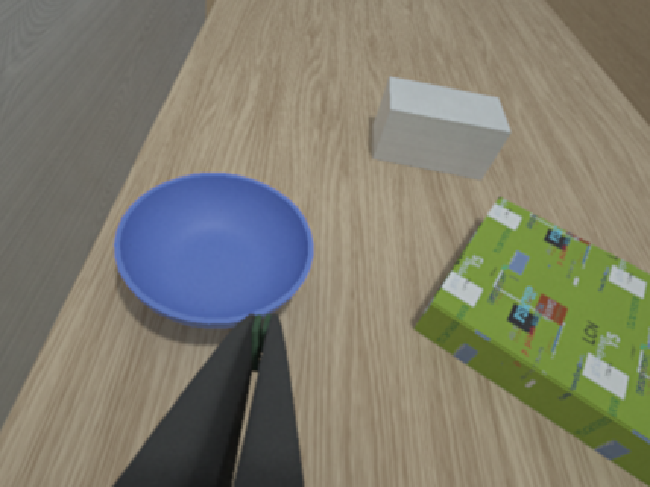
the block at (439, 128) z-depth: 35.3 cm.
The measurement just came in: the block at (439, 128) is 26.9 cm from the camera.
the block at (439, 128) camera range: 26.9 cm.
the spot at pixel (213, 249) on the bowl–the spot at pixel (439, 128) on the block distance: 15.3 cm.
